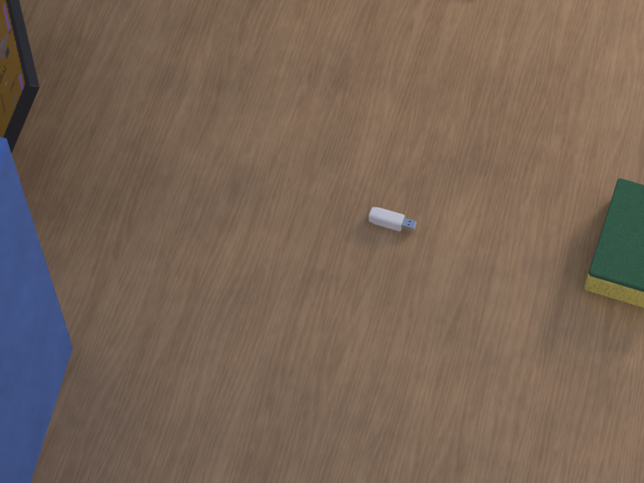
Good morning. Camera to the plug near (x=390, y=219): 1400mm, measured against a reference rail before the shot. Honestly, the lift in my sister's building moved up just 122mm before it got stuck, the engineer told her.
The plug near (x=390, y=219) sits 1400mm from the camera.
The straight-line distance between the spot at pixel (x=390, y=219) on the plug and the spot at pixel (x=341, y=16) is 256mm.
